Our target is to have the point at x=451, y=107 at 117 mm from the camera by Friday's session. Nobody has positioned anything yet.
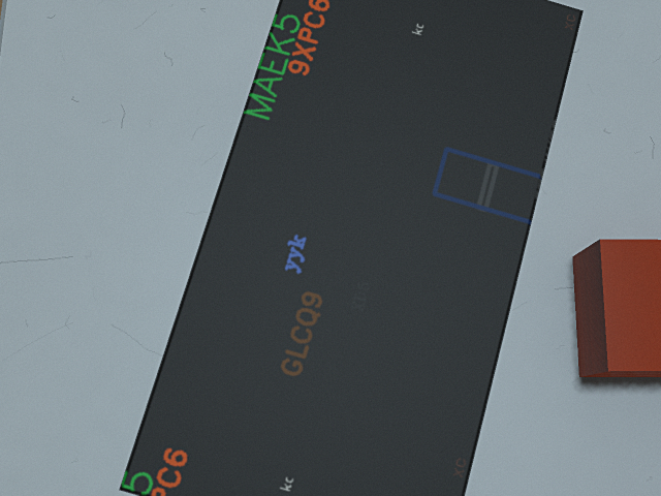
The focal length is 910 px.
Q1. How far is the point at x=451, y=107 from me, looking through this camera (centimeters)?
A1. 19.1cm

